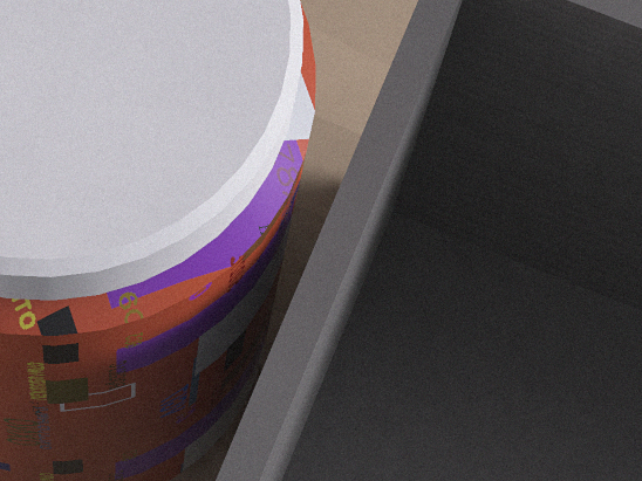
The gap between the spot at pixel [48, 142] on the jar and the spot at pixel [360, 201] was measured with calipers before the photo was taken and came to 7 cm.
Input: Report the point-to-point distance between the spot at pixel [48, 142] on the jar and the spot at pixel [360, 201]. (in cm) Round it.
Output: 7 cm
